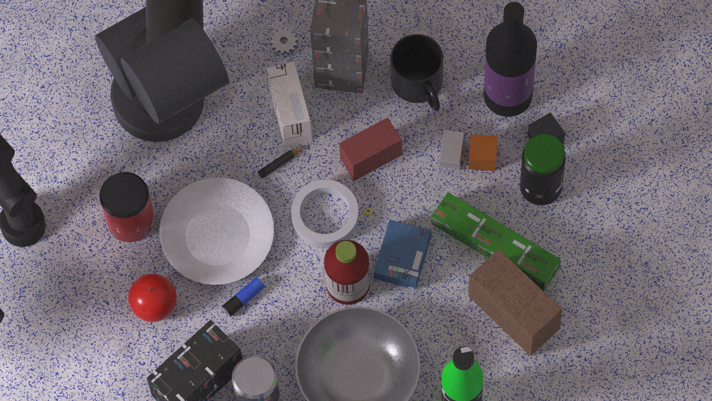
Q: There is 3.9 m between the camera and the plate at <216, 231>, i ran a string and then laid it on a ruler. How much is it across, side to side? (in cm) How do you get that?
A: Depth = 390.0 cm (from the question)
Opposite edges: (159, 231), (273, 231)
Apparent span = 273 - 159 = 114 px
Focal length ~ 2890 px
Real span = depth * apparent span / focal length = 390.0 * 114 / 2890 = 15.4 cm
